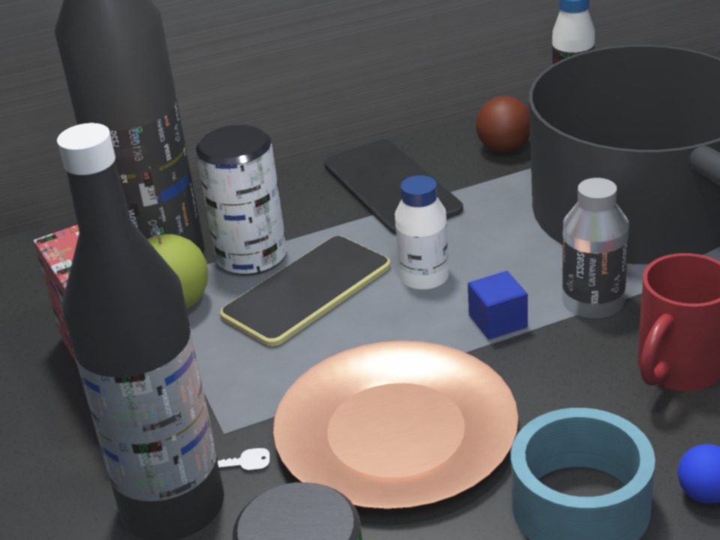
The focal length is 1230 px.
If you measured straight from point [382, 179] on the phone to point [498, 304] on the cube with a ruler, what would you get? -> Around 0.265 meters, point to point.
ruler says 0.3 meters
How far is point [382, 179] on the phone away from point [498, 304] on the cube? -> It comes to 0.3 meters.
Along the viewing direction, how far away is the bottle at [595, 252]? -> 1.106 meters from the camera.
